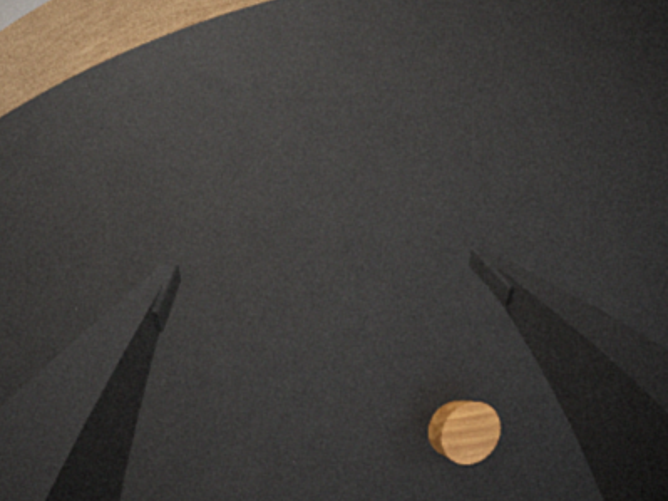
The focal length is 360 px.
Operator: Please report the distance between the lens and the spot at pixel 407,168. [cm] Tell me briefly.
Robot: 35.4 cm.
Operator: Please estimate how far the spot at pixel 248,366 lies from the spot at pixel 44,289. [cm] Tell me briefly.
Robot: Straight line: 25 cm.
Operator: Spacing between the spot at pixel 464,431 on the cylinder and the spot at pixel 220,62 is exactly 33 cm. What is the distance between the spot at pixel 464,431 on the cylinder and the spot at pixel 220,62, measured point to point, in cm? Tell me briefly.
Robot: Based on your figure, 33 cm.
